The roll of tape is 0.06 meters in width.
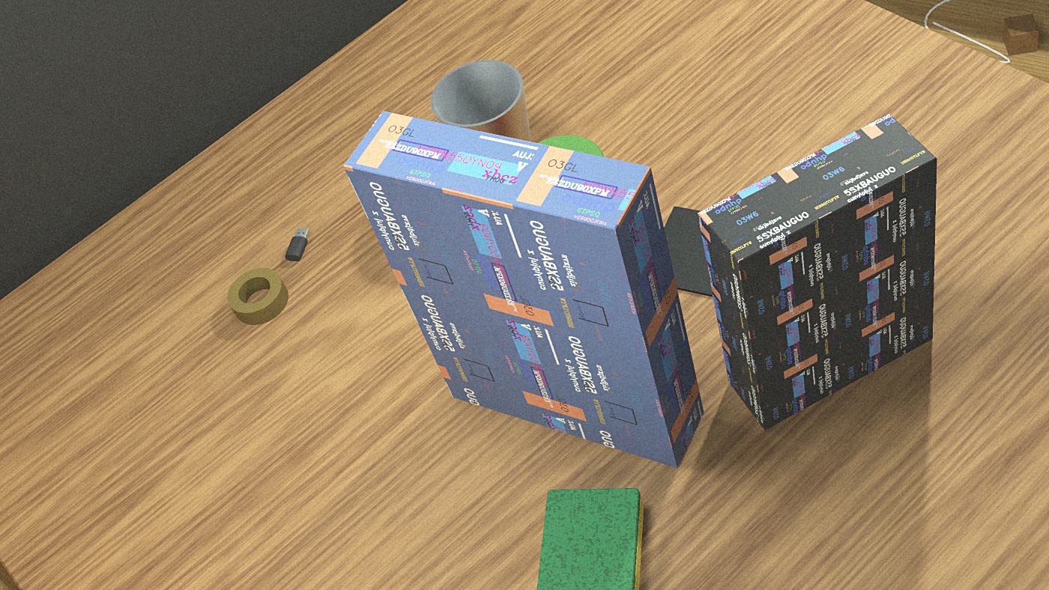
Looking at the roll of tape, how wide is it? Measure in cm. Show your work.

Physical span = 6.0 cm (as stated)
No estimate is needed, so the answer is 6.0 cm.
